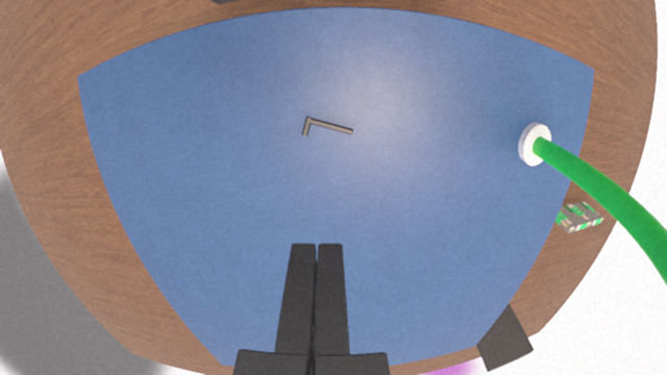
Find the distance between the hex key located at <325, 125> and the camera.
36.4 cm
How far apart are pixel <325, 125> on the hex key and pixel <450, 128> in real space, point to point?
21.2 cm
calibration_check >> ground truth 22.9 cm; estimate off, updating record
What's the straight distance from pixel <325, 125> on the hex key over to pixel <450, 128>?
22.9 cm
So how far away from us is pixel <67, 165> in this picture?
135.7 cm
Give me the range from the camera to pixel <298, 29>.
32.4 cm
